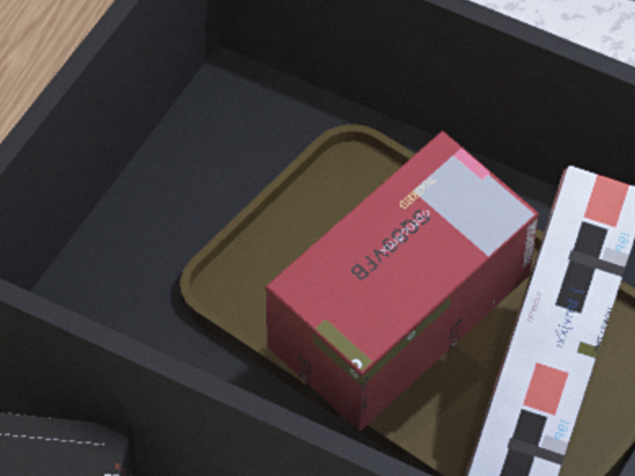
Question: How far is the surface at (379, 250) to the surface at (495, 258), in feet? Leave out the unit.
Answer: 0.2

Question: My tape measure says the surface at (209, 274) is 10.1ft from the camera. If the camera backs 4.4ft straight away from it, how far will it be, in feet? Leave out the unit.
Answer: 14.5

